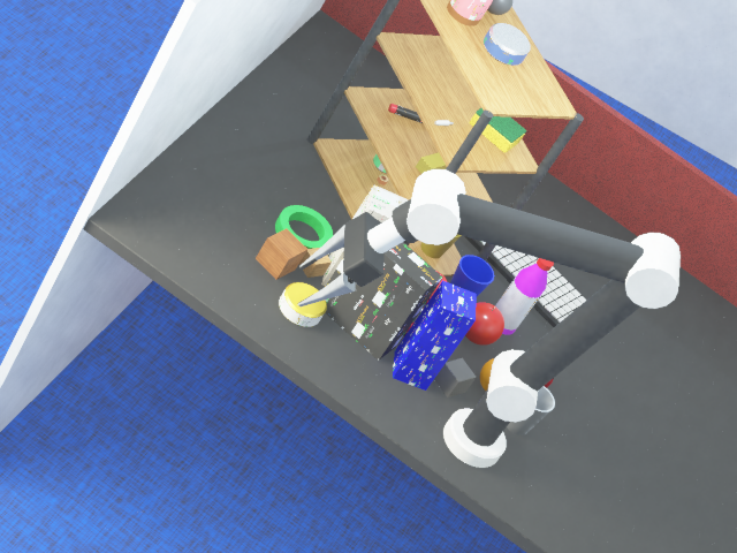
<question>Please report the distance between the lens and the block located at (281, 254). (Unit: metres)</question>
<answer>about 4.02 metres</answer>
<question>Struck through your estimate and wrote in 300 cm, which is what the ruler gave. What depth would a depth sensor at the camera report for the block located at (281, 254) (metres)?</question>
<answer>3 metres</answer>
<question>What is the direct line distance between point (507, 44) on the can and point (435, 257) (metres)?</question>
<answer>about 0.37 metres</answer>
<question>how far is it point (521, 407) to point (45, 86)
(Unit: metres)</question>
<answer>about 1.48 metres</answer>
